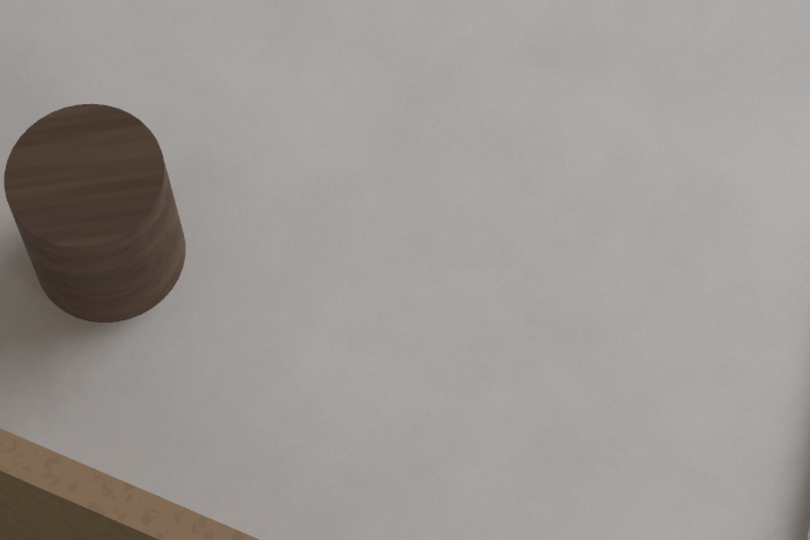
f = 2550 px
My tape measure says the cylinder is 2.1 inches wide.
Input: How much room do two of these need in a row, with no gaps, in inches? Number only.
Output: 4.2
